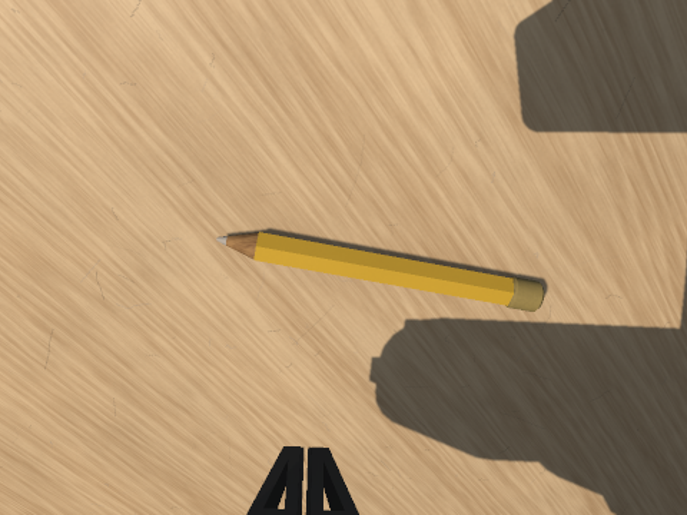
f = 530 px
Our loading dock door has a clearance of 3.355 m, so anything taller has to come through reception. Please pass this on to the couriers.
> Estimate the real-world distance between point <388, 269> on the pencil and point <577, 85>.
0.063 m
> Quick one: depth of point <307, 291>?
0.156 m
